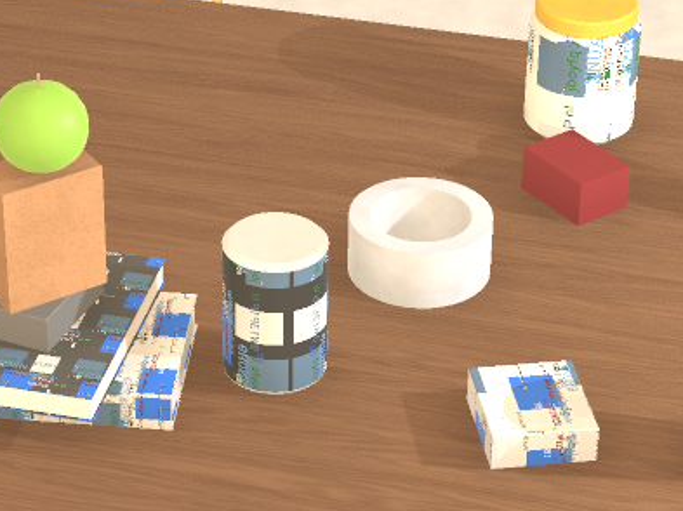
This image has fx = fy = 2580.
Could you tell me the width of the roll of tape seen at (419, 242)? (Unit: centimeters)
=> 10
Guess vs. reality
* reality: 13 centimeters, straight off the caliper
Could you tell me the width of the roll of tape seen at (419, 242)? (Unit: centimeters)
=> 13
